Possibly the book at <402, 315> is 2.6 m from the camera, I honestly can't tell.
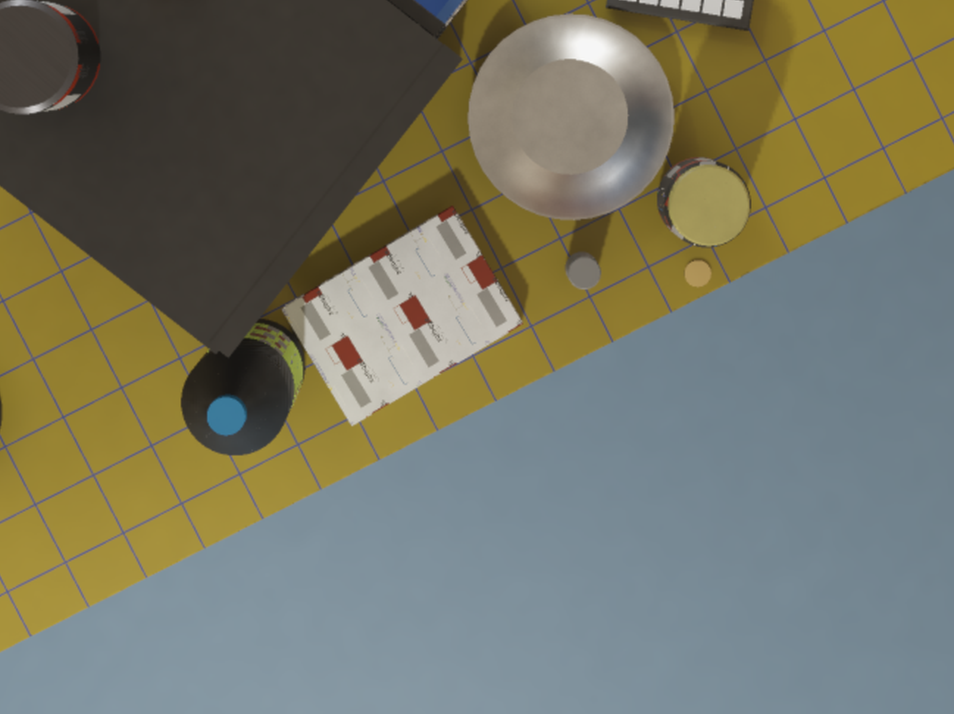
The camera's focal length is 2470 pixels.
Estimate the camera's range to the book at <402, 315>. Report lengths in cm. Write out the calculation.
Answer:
True size ≈ 12.2 cm
Edge pixels: (367, 257), (437, 373)
Apparent size = √((437 - 367)² + (373 - 257)²) = 135 px
Distance from the camera = focal length × true size / apparent size = 2470 × 12.2 / 135 = 223.2 cm
